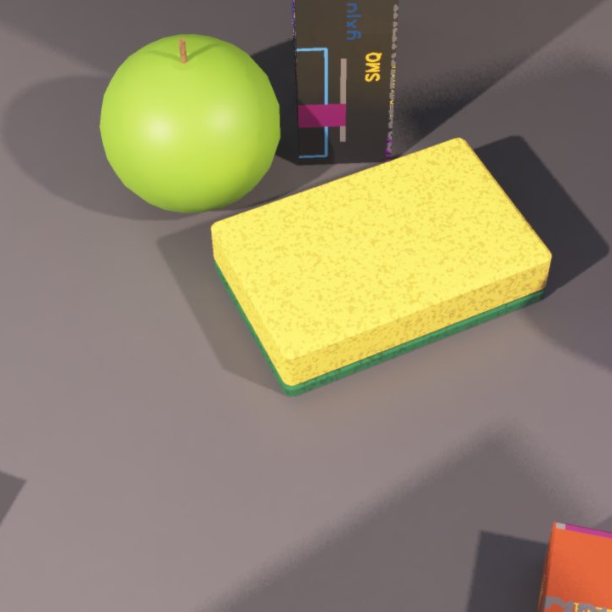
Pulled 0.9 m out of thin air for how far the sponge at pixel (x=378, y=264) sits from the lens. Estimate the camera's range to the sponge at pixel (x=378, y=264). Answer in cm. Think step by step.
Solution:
Real size: about 7.4 cm
Edge pixels: (349, 175), (417, 348)
Size in the image = sqrt((417 - 349)^2 + (348 - 175)^2) = 186 px
Focal length: about 1400 px
Distance = focal length * real size / size in the image = 1400 * 7.4 / 186 = 55.7 cm
